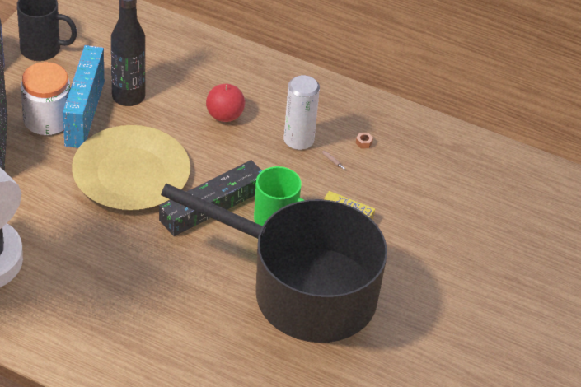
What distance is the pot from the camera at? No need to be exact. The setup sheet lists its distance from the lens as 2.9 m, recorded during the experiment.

2.9 m

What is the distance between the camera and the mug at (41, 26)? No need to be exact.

3.2 m

